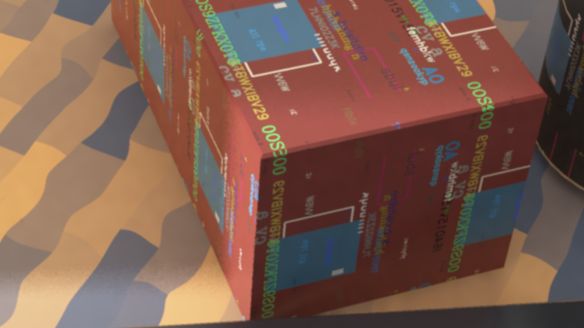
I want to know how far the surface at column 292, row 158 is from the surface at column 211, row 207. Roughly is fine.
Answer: around 6 cm
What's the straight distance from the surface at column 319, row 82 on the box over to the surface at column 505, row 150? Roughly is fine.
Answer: around 5 cm
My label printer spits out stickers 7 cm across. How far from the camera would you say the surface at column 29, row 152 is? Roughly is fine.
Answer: around 42 cm
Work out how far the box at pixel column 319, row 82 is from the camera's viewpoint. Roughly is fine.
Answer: around 35 cm
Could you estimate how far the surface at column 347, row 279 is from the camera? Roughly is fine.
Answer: around 37 cm
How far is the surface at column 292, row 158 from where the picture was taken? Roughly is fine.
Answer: around 33 cm
